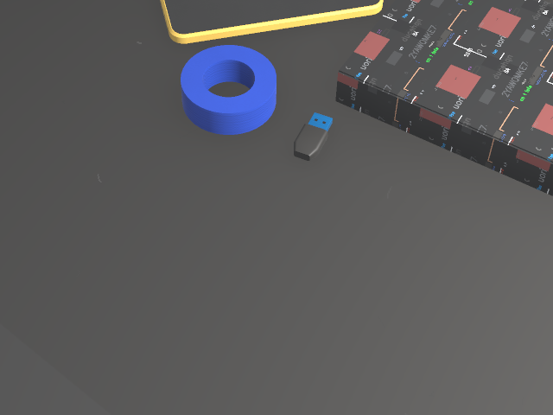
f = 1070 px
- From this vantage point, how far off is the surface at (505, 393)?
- 0.544 m
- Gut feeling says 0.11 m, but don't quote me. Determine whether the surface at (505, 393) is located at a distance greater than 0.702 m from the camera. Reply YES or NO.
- NO
